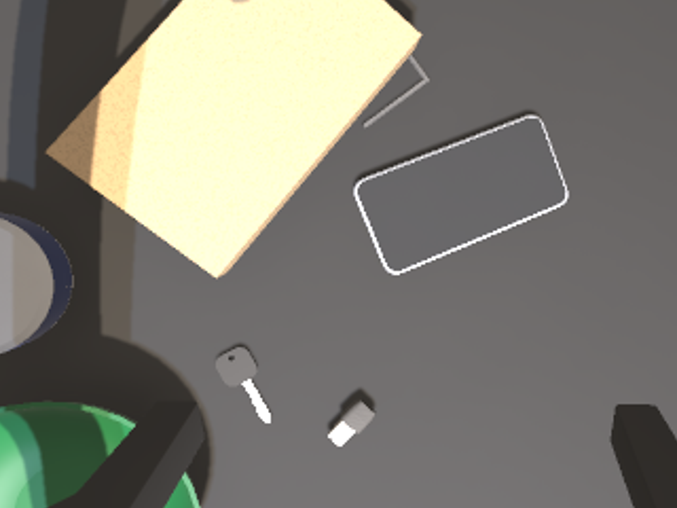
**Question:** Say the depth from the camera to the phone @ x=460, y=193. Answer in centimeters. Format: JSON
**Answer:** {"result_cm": 40.7}

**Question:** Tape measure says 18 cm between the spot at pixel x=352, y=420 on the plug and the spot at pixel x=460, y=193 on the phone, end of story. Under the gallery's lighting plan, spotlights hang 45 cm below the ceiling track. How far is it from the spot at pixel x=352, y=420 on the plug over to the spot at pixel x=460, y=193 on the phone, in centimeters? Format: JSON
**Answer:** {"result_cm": 18}

